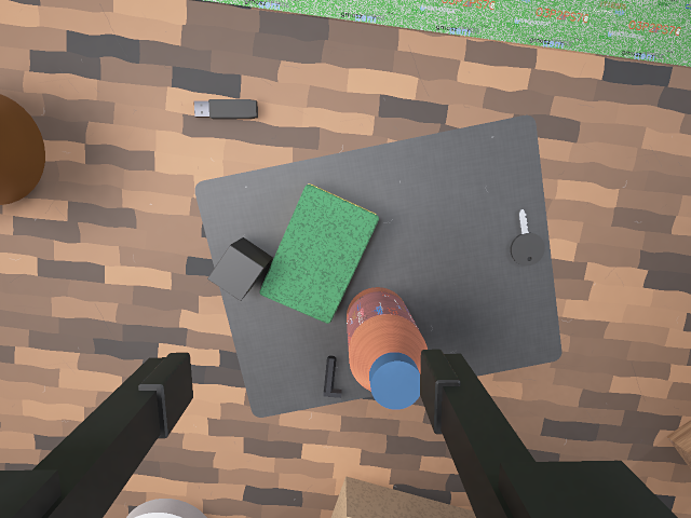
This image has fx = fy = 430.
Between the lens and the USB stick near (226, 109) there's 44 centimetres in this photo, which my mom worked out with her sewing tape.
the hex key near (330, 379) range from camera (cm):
49.7
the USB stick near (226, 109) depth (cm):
44
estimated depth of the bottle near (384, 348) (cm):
34.9
